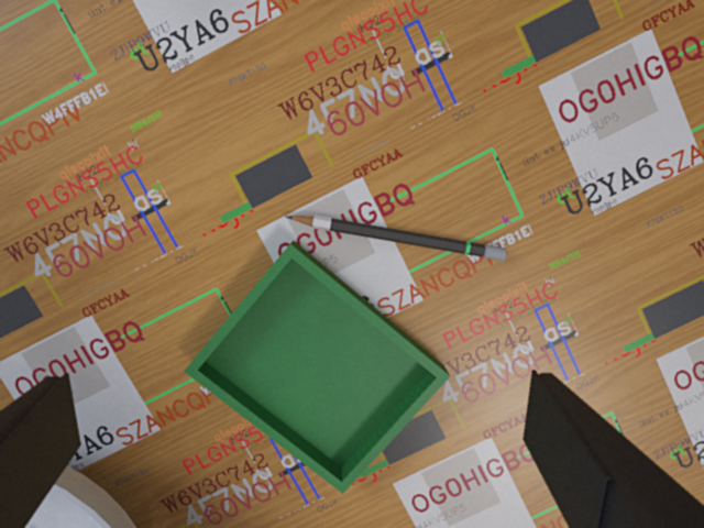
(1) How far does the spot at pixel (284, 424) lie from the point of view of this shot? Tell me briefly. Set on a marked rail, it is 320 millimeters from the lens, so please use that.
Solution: That's 320 millimeters.
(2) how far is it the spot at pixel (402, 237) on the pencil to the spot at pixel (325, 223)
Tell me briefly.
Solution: Straight line: 43 millimeters.
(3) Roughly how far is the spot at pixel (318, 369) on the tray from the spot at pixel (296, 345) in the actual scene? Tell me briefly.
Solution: 19 millimeters
